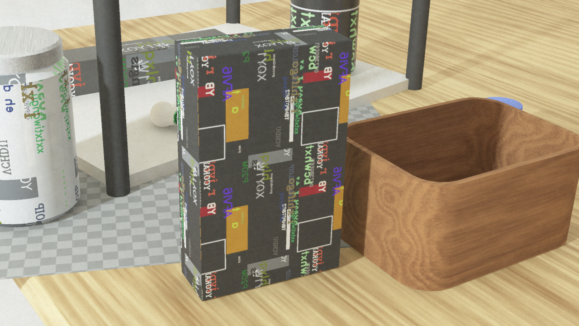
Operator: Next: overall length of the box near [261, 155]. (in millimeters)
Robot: 170 mm.
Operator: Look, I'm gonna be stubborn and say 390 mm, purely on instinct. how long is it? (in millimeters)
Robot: 170 mm.
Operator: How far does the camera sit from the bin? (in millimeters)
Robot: 541 mm.
